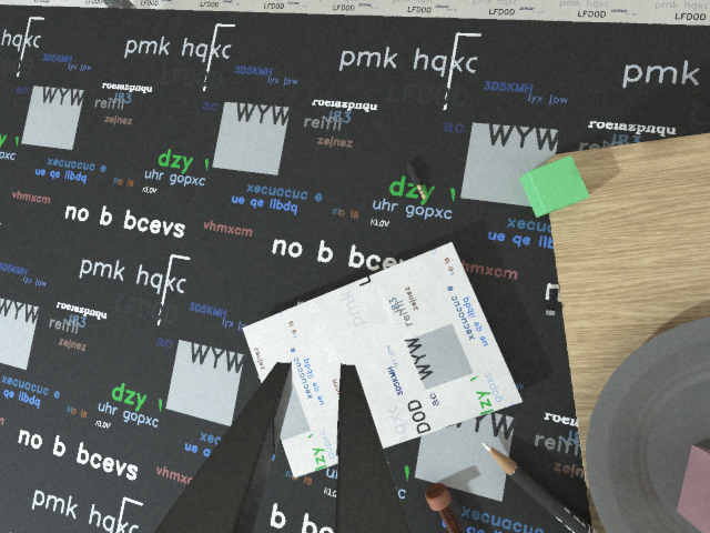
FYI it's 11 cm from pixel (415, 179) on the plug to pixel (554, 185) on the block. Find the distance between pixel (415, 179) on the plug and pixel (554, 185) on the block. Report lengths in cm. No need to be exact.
11 cm
